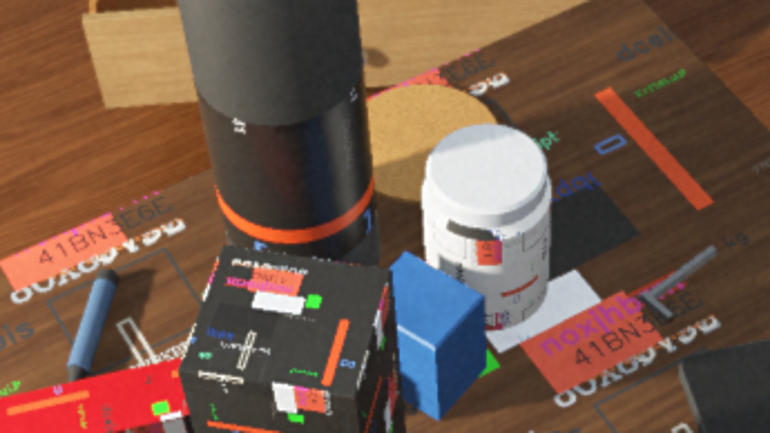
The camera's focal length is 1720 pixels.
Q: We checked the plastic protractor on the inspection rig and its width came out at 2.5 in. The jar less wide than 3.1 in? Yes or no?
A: yes
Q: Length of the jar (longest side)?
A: 4.6 in
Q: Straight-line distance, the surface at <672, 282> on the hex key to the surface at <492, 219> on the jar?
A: 5.7 in
